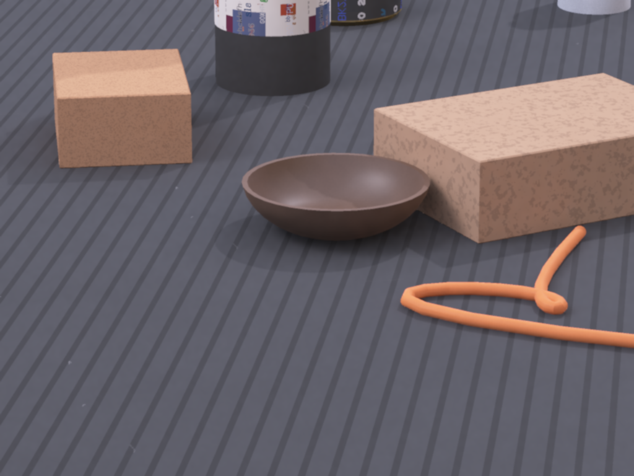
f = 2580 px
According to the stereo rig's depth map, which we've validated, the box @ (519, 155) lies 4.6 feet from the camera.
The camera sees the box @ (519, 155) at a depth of 4.6 feet.
